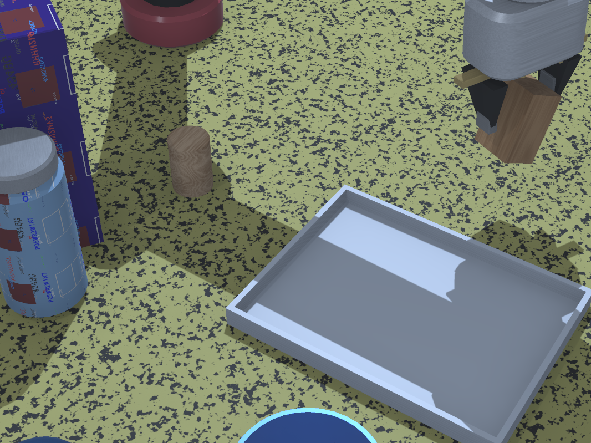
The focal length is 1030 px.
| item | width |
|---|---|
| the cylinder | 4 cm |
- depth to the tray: 93 cm
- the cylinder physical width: 4 cm
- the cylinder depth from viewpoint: 101 cm
